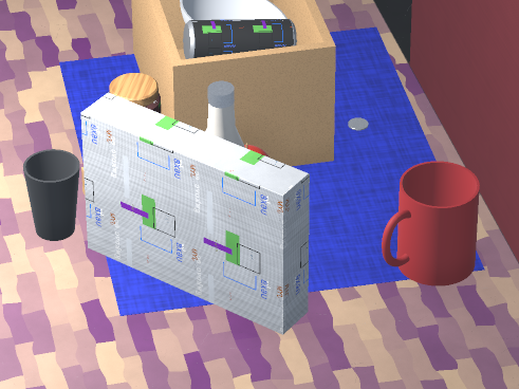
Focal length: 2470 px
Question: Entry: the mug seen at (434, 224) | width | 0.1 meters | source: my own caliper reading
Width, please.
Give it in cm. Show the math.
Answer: True size = 10.0 cm, as given
There's nothing to calculate: the width is 10.0 cm.
